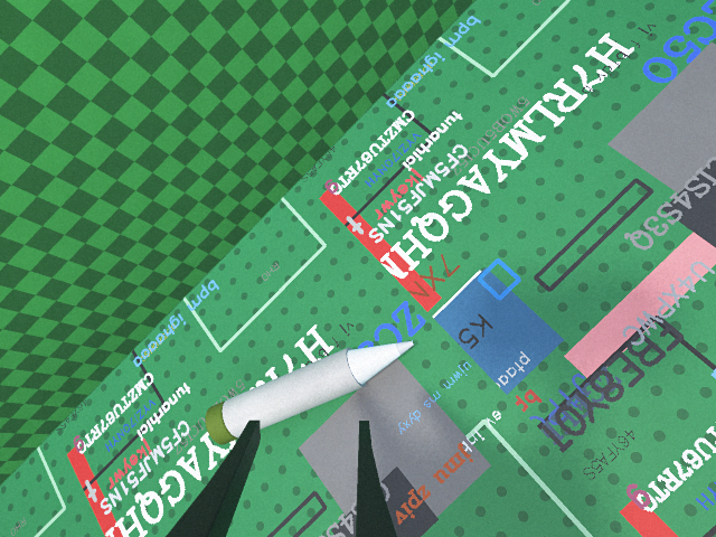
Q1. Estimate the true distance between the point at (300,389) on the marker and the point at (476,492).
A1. It comes to 8.5 cm.

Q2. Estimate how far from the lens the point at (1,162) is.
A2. 42.1 cm or so.

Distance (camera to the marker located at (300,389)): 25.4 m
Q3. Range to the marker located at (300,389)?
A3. About 25.4 cm, going by the photo. Is 25.4 m a typo?

